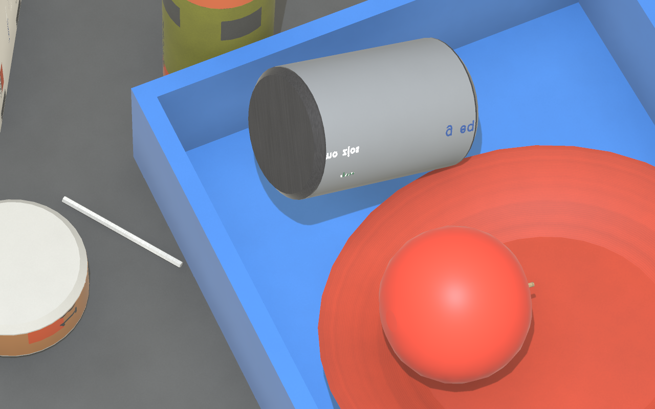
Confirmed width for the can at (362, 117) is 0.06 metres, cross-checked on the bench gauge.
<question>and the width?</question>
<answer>0.06 metres.</answer>
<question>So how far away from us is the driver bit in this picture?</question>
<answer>About 1.21 metres.</answer>
